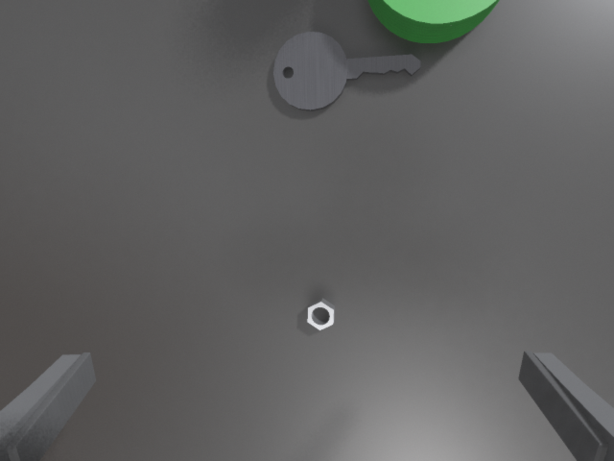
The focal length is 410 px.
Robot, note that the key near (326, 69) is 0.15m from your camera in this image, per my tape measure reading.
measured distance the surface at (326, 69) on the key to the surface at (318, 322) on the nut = 0.095m
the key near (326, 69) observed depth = 0.15m
